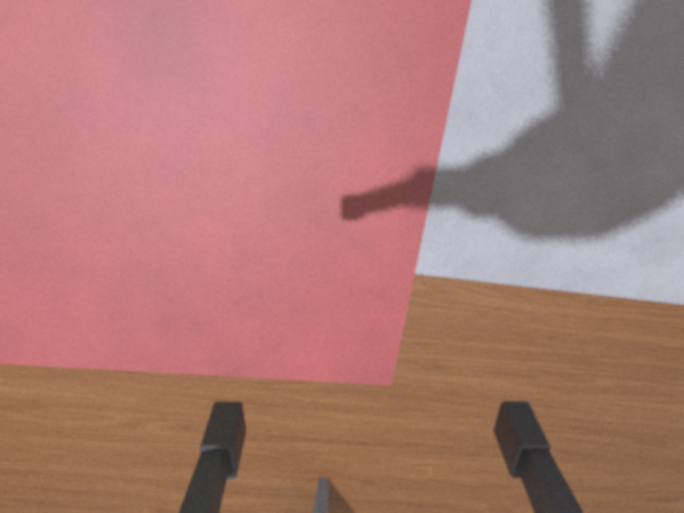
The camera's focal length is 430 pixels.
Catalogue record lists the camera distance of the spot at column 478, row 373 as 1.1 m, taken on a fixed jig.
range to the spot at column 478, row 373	1.1 m
